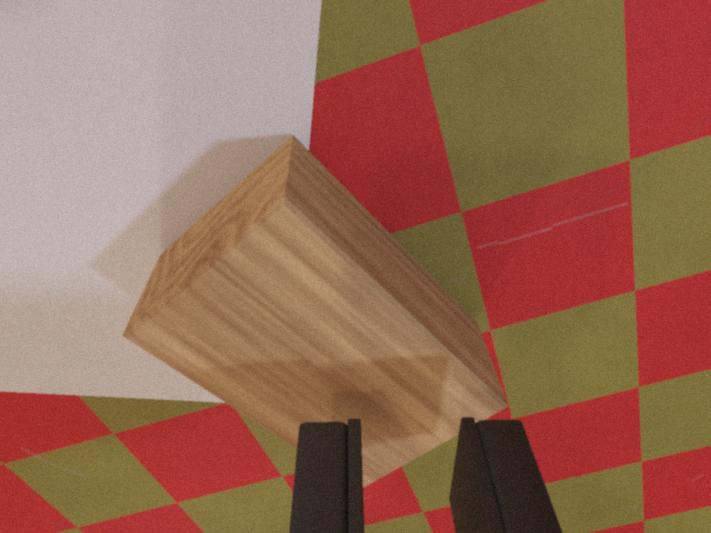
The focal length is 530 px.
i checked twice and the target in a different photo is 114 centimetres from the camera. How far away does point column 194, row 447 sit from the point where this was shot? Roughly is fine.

16 centimetres

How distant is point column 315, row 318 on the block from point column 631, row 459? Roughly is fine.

13 centimetres

